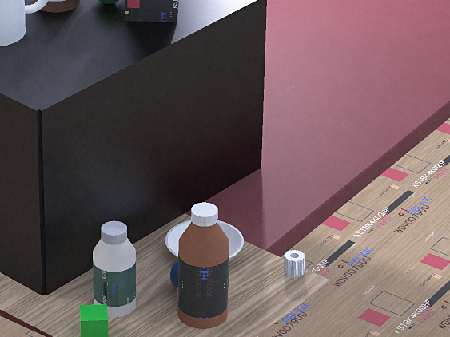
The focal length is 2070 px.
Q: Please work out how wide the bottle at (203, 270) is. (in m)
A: 0.06
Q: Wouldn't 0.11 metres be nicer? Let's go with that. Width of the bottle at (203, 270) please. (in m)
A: 0.06
